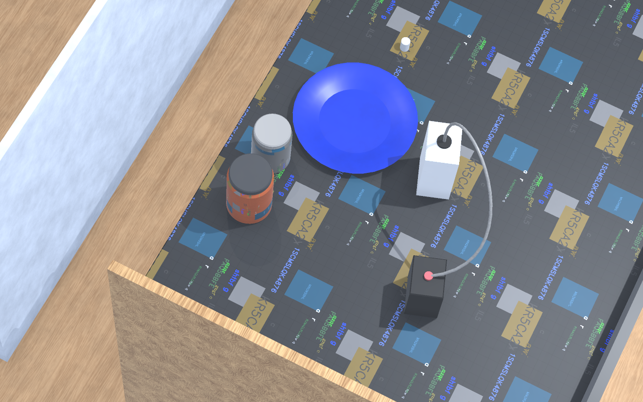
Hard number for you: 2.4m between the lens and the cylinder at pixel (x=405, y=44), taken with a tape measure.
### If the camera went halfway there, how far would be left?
1.2m

